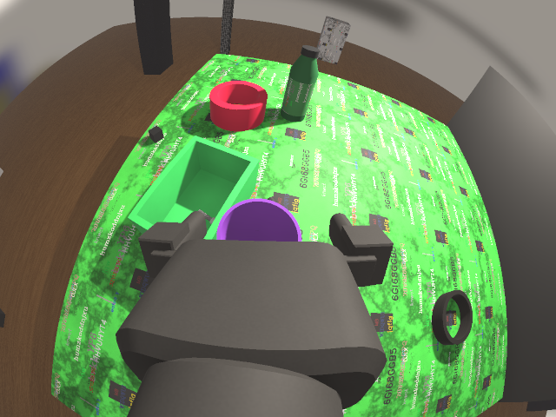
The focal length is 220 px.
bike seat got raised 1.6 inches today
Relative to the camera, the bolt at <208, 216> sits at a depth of 10.6 inches.
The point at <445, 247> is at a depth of 12.7 inches.
